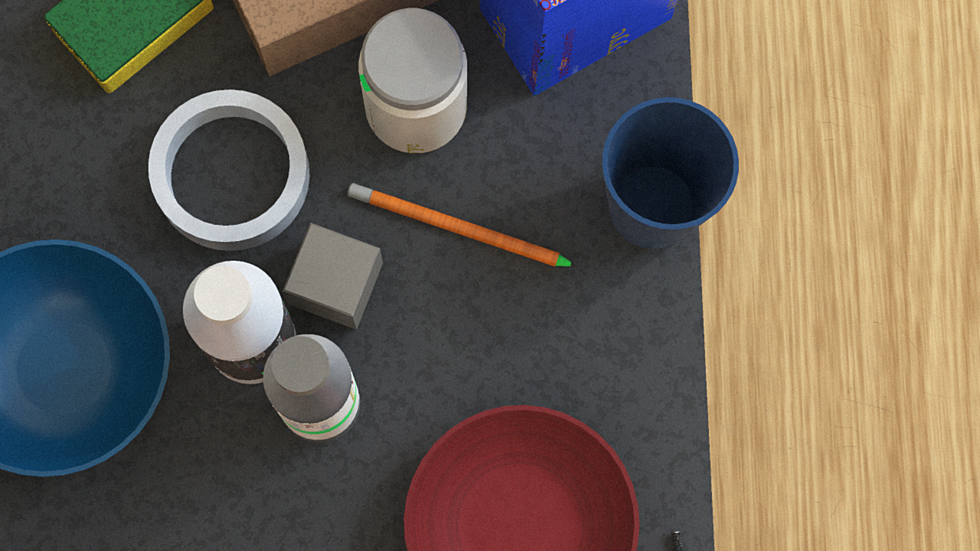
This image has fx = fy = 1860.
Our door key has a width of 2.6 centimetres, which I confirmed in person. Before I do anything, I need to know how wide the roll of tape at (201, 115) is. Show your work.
Depth ≈ 113.0 cm
Edges: (165, 213), (295, 126)
Apparent size = √((295 − 165)² + (213 − 126)²) = 156 px
Real size = depth × apparent size / focal length = 113.0 × 156 / 1860 = 9.5 cm
